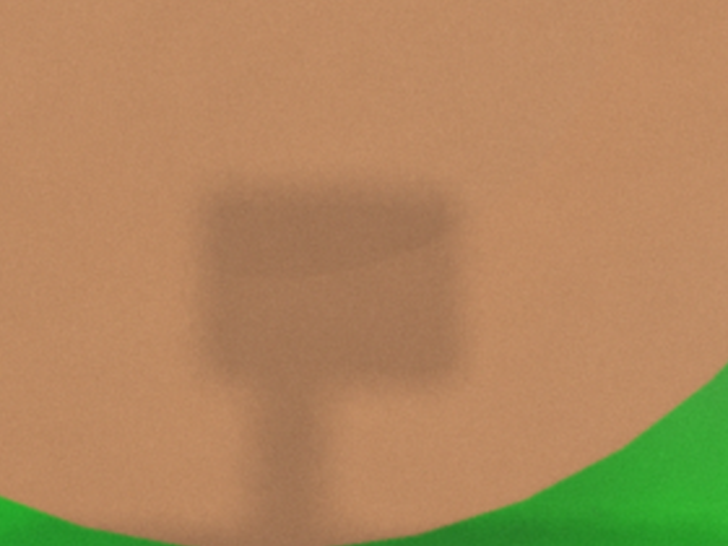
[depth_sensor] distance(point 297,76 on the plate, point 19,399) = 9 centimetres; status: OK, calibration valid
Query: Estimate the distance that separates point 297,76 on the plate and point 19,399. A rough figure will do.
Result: I get 9 centimetres.
